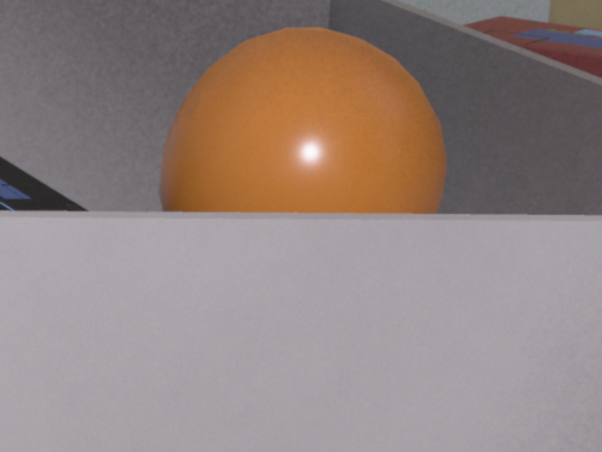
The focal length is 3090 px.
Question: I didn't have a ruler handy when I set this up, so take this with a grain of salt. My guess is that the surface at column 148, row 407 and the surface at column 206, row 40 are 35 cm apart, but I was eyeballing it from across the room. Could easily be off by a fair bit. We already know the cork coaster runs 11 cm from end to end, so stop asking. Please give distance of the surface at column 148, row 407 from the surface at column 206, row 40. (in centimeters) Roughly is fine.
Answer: Around 40 cm.

